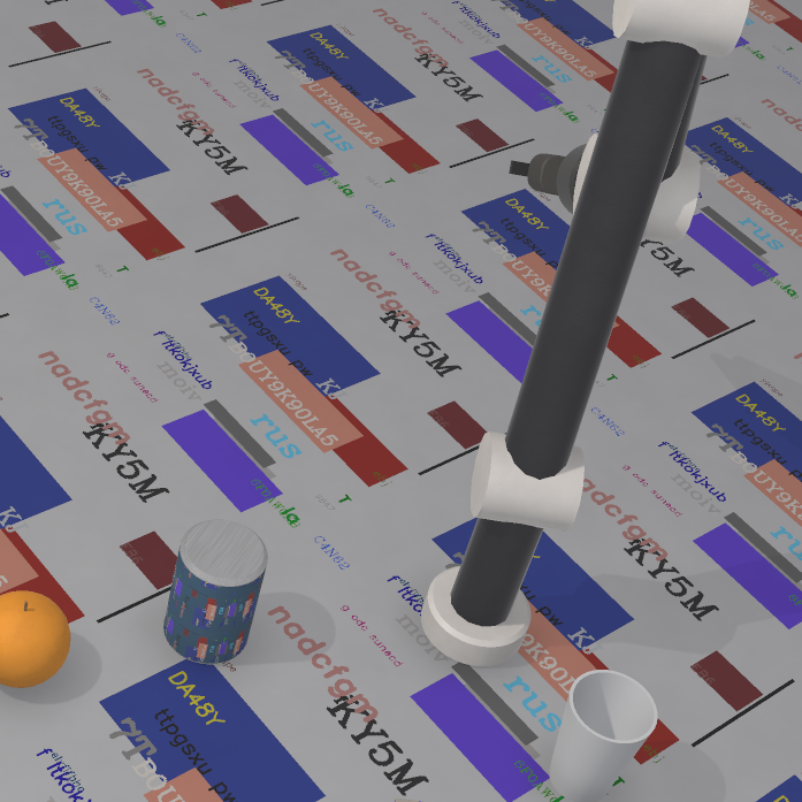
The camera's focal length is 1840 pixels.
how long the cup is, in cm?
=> about 11 cm
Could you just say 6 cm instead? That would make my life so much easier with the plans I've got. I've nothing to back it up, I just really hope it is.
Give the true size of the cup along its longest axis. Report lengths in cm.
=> about 11 cm
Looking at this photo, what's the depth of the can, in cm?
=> about 151 cm
